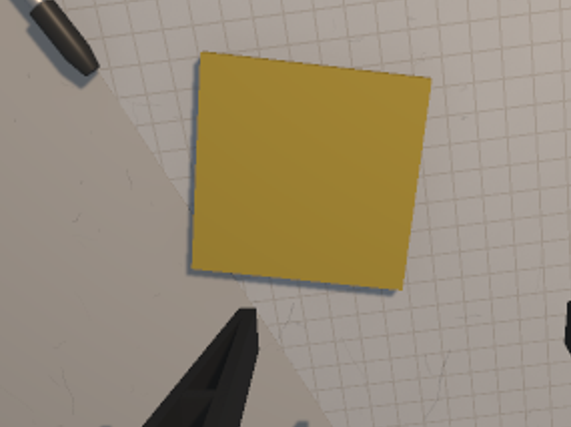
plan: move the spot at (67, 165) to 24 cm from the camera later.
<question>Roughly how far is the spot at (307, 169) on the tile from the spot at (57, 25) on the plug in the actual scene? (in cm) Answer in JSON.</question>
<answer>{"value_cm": 8.6}</answer>
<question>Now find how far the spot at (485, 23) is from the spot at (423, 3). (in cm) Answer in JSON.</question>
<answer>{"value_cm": 2}</answer>
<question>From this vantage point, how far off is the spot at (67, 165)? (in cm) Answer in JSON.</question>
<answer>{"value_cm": 23.6}</answer>
